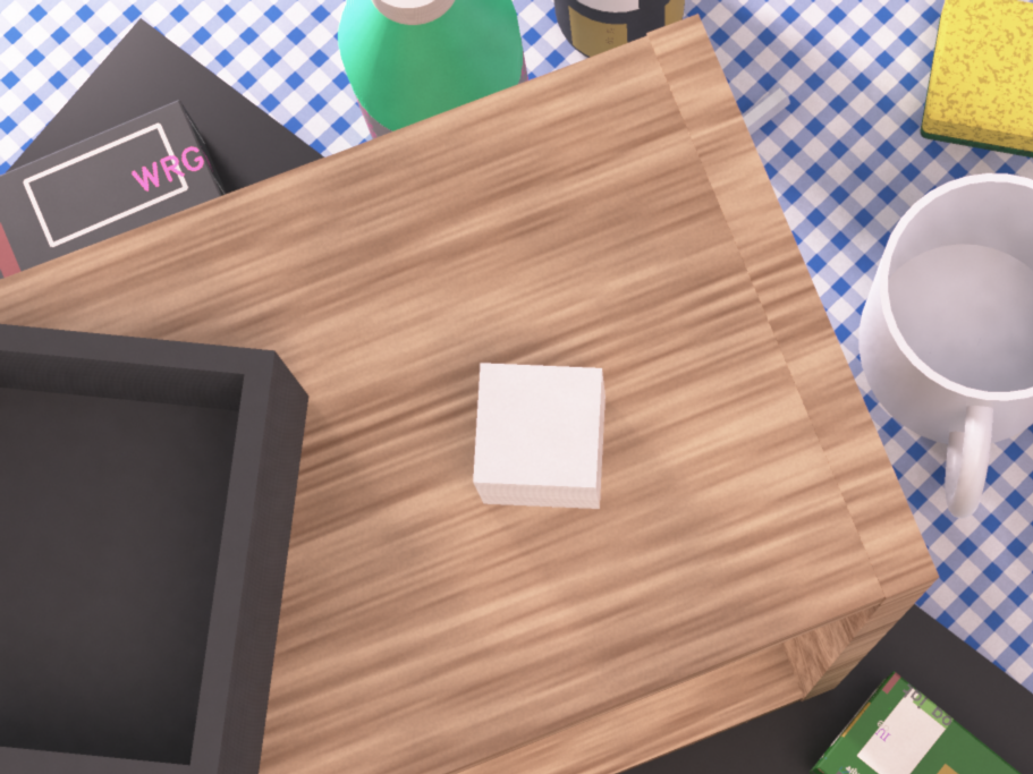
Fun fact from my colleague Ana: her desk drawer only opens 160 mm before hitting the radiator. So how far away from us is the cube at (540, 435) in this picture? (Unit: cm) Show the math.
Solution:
Physical size ≈ 2.9 cm
Endpoints: (476, 432), (602, 439)
Apparent size = √((602 - 476)² + (439 - 432)²) = 126 px
Focal length ≈ 2050 px
Distance from the camera = focal length · physical size / apparent size = 2050 · 2.9 / 126 = 47.2 cm
